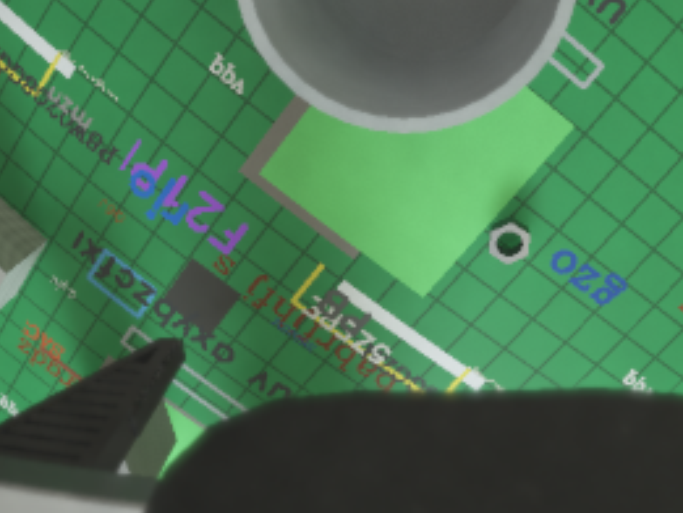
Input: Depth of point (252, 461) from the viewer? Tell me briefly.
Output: 67 millimetres, roughly.
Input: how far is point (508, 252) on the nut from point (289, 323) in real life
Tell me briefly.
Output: Around 83 millimetres, point to point.
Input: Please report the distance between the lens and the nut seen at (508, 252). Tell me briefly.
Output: 261 millimetres.
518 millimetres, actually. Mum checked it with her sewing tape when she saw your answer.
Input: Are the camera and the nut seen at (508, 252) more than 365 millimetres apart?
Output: yes
